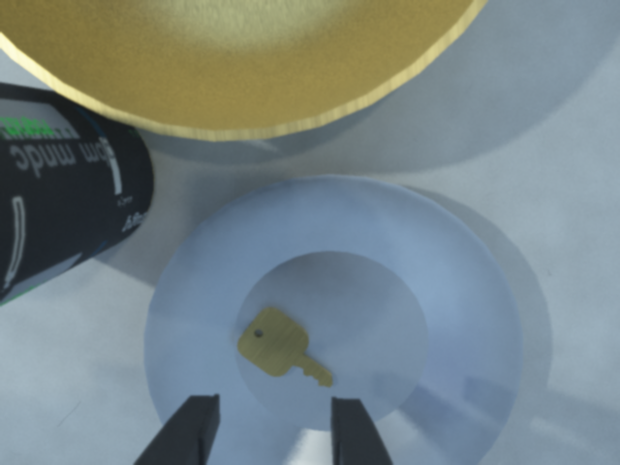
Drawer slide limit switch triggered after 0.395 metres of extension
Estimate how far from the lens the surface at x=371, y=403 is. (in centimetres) 21.2 cm
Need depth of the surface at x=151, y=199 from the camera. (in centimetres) 19.4 cm
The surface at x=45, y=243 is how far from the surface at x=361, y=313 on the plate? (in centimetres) 12.8 cm
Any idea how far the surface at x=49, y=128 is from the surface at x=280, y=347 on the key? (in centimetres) 12.5 cm
